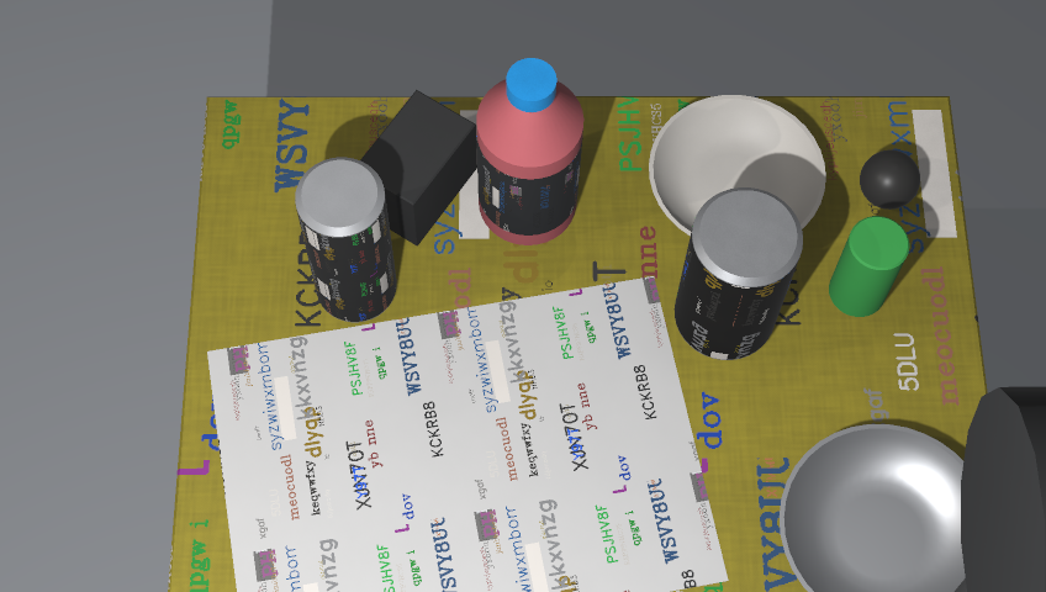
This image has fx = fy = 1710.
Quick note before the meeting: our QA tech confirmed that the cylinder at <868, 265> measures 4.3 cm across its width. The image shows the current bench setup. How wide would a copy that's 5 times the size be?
That comes to 21.5 cm.
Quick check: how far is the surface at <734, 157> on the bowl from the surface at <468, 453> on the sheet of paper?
It comes to 32.5 cm.
